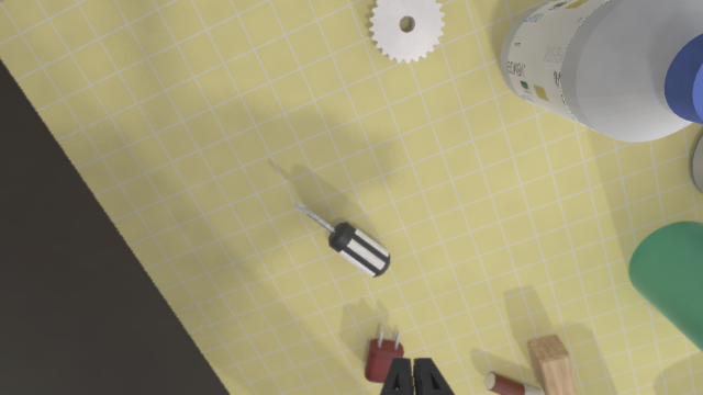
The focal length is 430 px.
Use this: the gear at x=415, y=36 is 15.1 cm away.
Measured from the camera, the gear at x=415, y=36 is 15.1 cm away.
